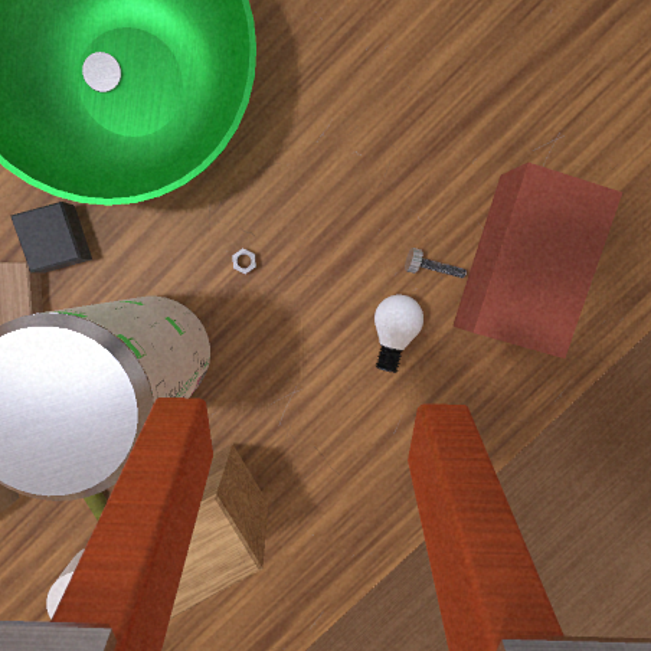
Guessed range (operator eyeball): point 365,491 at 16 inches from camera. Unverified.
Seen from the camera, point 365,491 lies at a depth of 11 inches.
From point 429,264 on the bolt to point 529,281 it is 2 inches.
